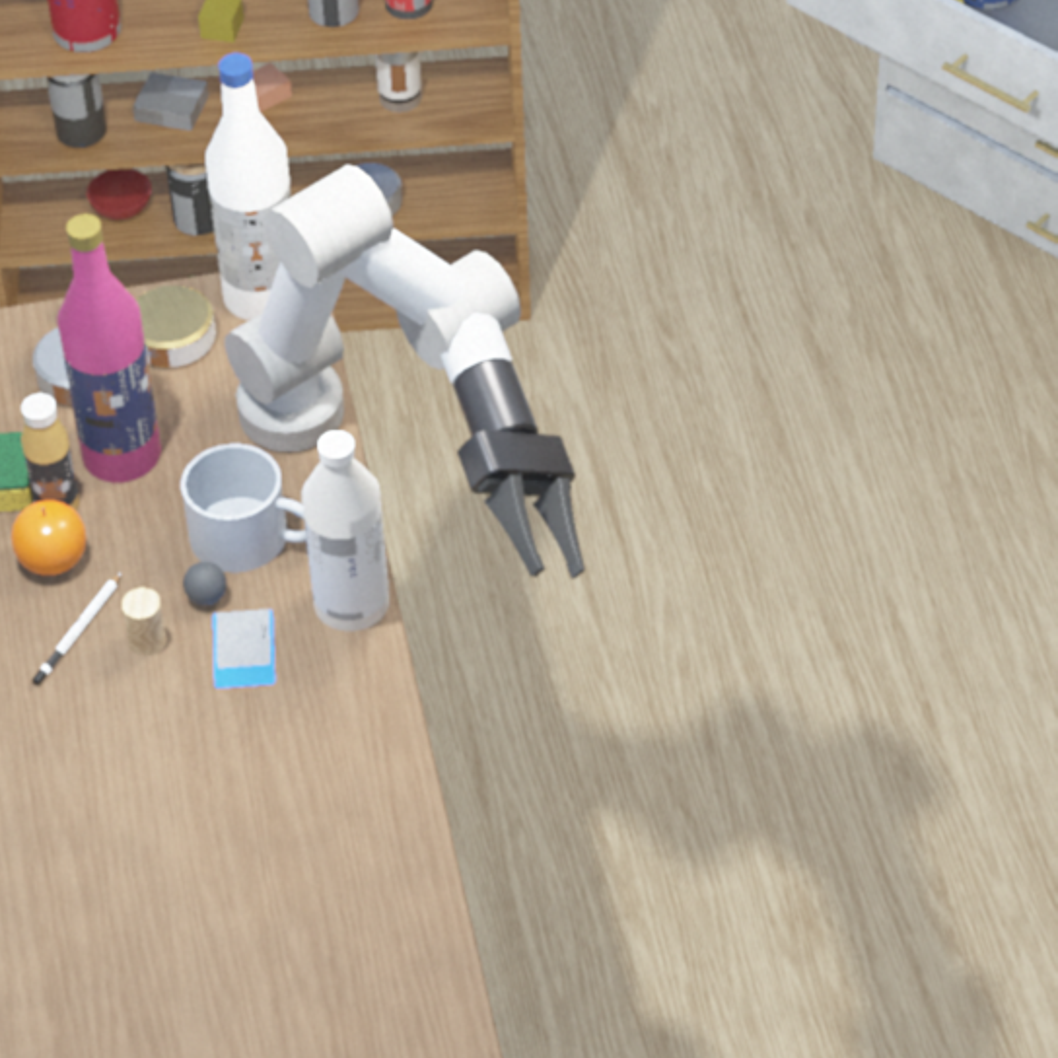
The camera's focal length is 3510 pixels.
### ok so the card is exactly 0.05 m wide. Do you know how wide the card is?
0.05 m

